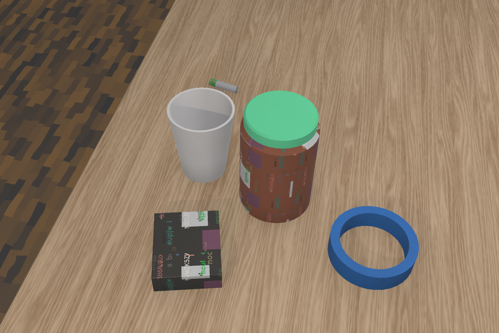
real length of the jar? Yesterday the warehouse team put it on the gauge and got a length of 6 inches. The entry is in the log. 6 inches
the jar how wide 3.2 inches
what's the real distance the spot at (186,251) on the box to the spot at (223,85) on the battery 12 inches
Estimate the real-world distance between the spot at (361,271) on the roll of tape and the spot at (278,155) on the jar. 5.9 inches
